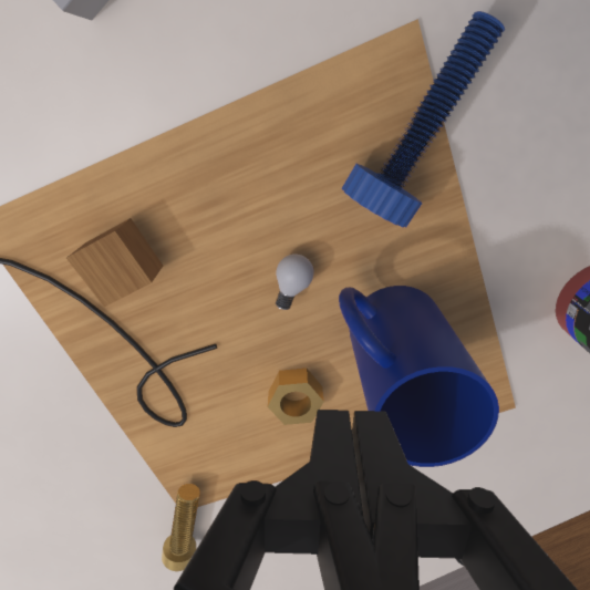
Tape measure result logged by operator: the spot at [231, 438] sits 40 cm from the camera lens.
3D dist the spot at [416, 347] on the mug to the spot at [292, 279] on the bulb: 9.4 cm
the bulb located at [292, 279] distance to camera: 30.9 cm
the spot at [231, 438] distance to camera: 40 cm
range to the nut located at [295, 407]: 37.5 cm
